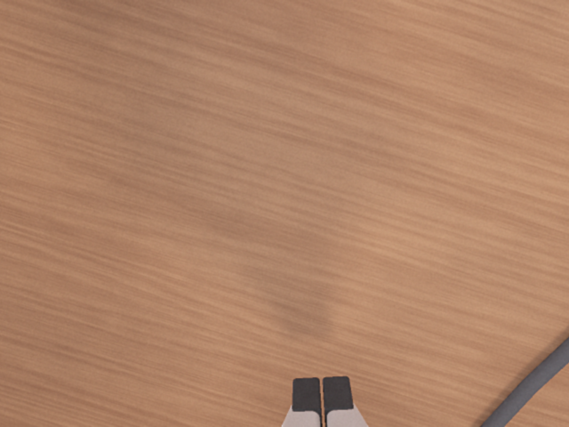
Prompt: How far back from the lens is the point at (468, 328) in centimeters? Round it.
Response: Looks like 16 centimeters.

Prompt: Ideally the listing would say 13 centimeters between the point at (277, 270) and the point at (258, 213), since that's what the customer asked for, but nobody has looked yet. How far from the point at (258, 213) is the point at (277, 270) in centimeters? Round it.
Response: Just about 2 centimeters.

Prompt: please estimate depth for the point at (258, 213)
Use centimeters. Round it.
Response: Looks like 15 centimeters.

